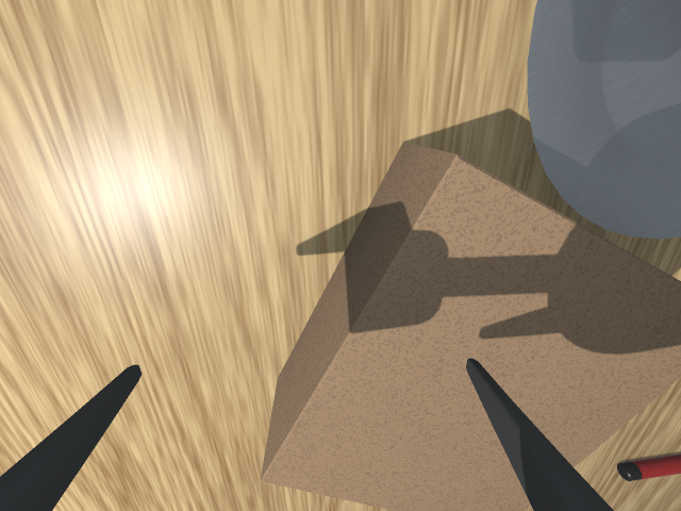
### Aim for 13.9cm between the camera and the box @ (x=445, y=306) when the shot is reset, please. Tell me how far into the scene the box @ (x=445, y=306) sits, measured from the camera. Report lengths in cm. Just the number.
10.5

